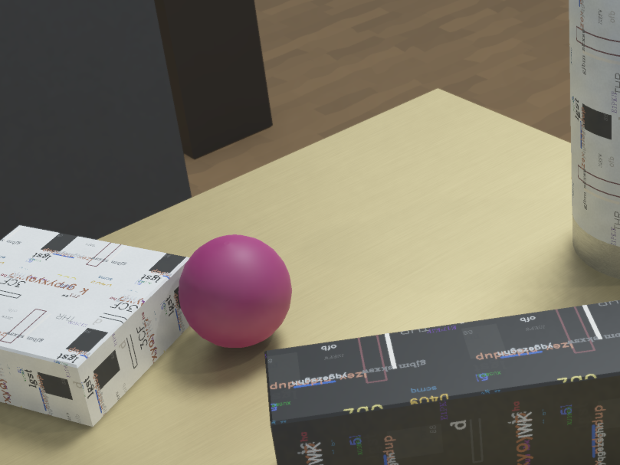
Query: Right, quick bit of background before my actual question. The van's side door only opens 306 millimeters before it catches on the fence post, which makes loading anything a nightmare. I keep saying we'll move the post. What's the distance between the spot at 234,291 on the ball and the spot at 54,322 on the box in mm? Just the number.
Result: 68
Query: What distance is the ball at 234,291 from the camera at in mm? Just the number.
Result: 464
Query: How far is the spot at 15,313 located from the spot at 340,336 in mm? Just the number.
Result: 122
